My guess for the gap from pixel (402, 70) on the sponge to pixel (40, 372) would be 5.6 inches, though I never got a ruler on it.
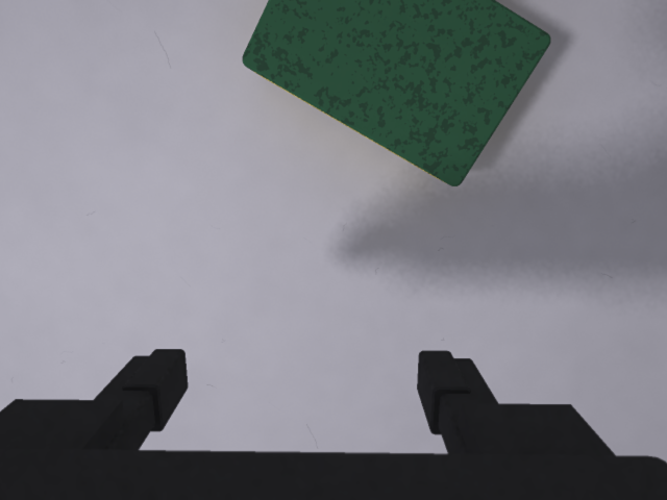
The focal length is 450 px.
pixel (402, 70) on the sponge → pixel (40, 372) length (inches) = 9.3
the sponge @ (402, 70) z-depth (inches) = 6.3
